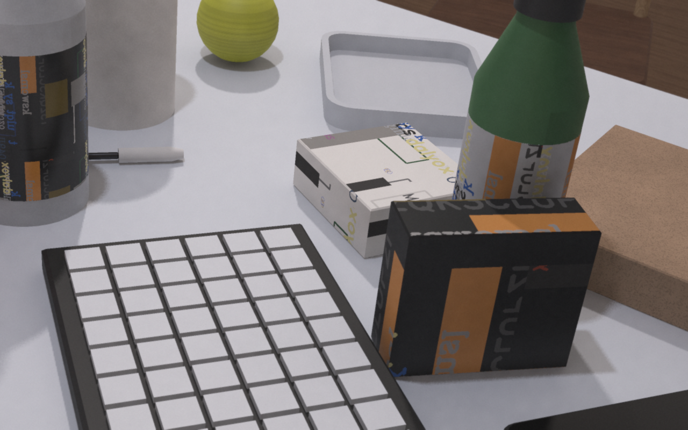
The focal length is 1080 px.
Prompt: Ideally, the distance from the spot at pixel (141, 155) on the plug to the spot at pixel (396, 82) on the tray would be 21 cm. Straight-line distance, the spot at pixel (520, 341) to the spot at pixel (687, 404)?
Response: Just about 7.6 cm.

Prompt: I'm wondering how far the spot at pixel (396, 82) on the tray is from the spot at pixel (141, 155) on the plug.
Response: Around 21.1 cm.

